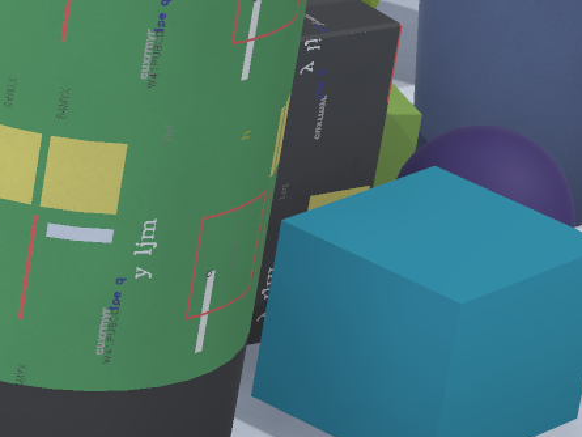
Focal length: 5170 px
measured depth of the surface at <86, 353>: 1.016 m
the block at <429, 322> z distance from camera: 1.089 m
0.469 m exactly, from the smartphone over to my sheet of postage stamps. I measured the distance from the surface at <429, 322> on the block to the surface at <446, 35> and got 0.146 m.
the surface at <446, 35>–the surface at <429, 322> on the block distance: 0.146 m
